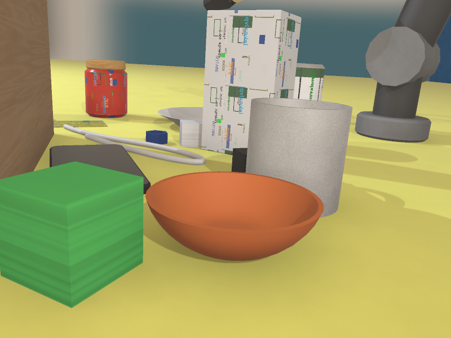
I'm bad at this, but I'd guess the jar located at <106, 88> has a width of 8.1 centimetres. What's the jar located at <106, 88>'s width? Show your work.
Depth ≈ 67.7 cm
Edges: (85, 88), (127, 88)
Apparent size = 127 - 85 = 42 px
Focal length ≈ 400 px
Real size = depth * apparent size / focal length = 67.7 * 42 / 400 = 7.1 cm
